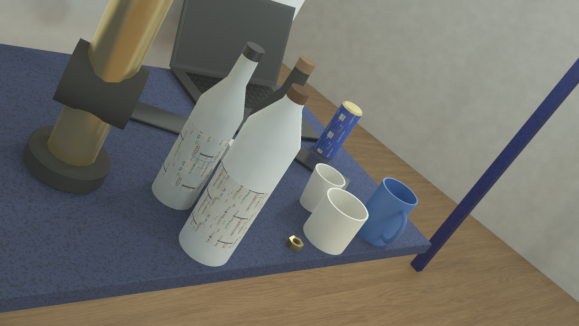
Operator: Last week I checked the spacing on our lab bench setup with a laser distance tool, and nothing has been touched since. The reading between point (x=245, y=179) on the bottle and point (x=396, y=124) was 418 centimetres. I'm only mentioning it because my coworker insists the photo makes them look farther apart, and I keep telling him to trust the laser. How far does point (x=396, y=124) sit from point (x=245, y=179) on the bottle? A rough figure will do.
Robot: 418 centimetres
